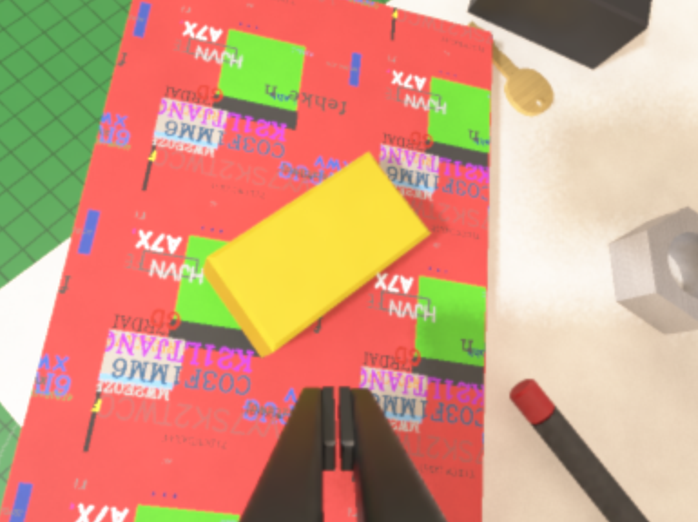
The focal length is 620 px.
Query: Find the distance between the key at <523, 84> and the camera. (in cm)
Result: 24.9
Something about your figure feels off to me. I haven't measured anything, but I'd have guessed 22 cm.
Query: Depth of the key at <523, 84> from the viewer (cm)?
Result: 24.9
